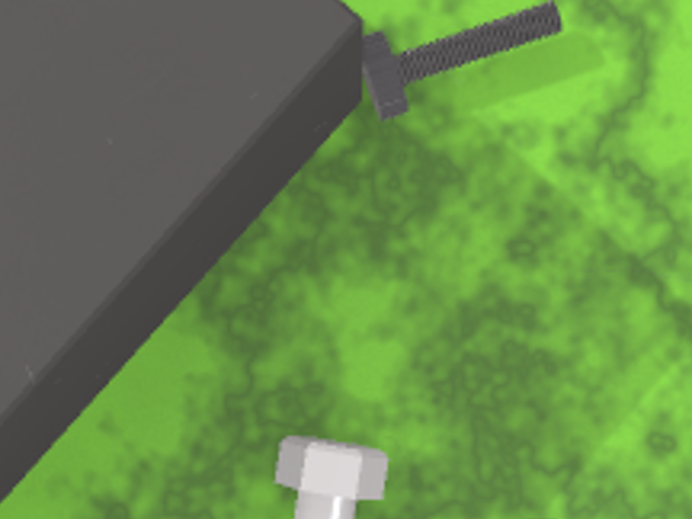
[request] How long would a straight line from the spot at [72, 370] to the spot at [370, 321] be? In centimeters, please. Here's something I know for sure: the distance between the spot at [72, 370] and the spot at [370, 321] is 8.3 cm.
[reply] 8.3
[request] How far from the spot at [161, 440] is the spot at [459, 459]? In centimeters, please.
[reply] 6.6
